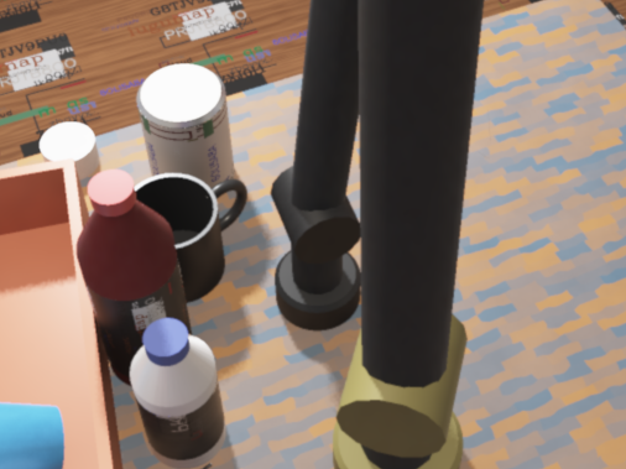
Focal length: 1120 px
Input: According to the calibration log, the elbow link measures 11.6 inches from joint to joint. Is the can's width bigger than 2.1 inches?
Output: yes
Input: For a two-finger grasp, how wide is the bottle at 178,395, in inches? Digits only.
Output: 2.2
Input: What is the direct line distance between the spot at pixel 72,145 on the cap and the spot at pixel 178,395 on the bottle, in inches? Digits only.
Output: 13
